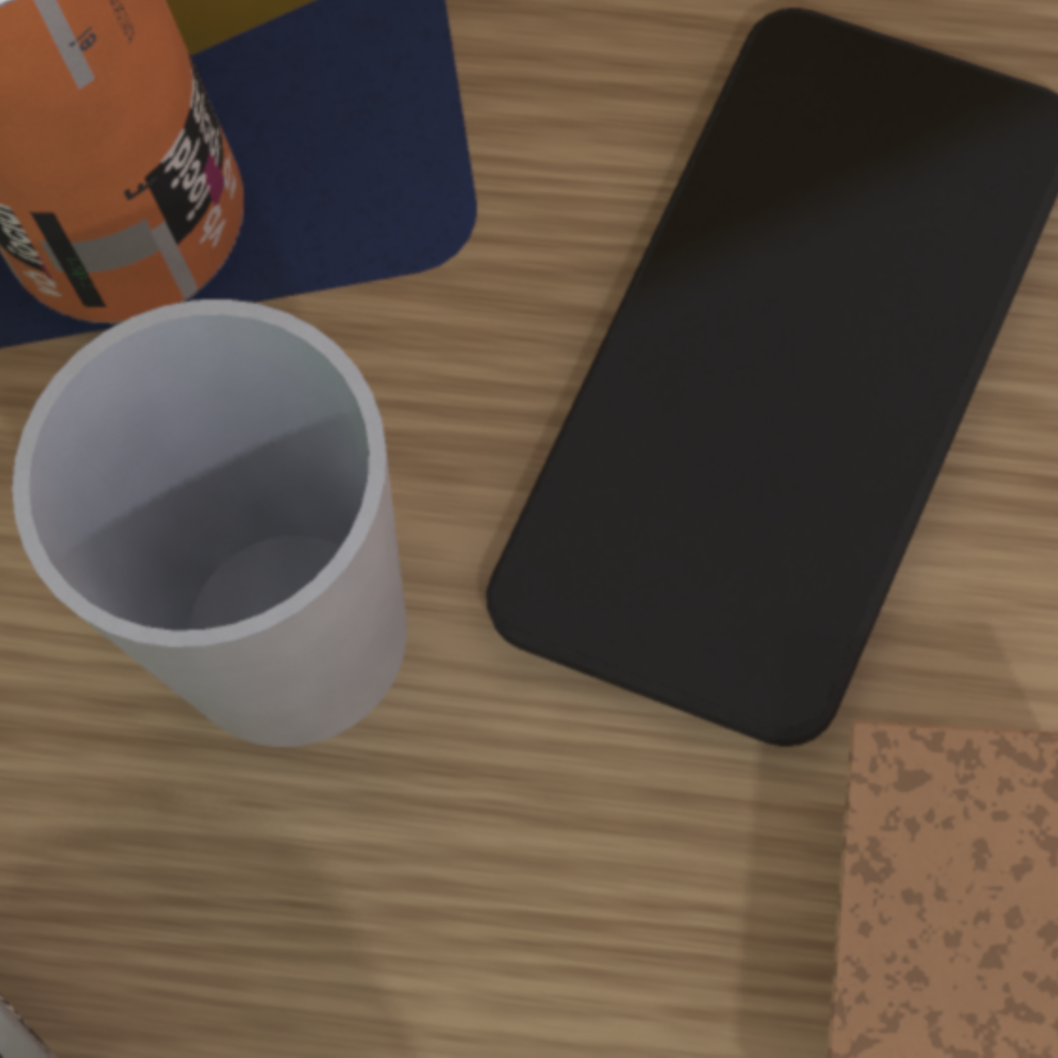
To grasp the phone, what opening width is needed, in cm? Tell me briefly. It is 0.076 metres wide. 7.6 cm wide.
